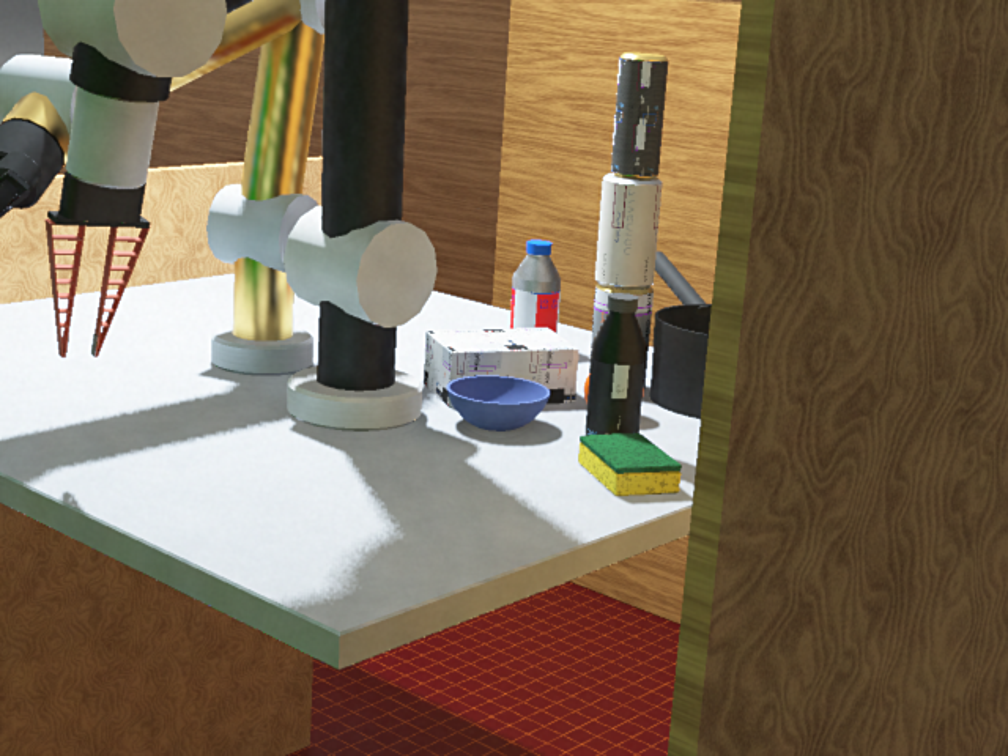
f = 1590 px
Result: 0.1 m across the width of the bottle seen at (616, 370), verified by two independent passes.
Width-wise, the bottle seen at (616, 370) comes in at 0.1 m.
